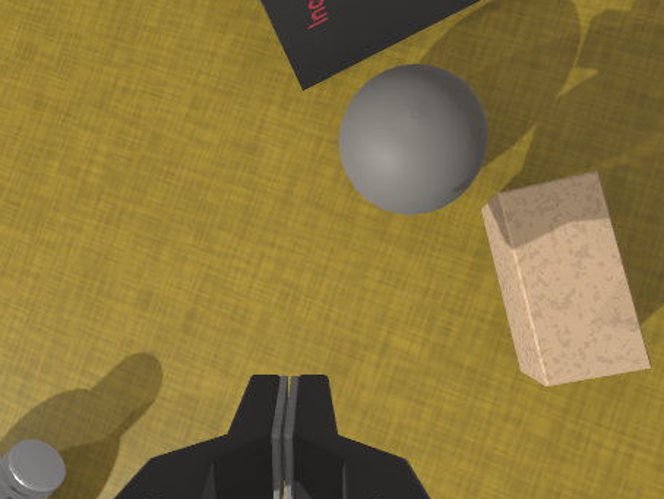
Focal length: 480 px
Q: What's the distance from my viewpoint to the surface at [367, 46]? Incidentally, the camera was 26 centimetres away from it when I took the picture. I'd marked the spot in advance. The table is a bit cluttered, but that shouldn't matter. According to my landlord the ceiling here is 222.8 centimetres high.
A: 26 centimetres
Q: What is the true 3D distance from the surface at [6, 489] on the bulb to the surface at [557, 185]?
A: 29.1 centimetres
